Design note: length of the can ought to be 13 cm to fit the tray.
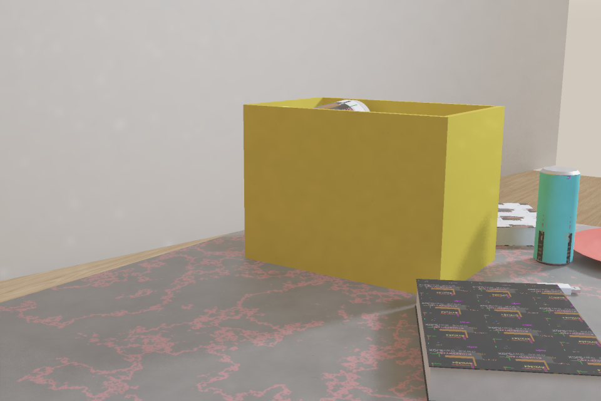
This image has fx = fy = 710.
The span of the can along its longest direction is 13.7 cm.
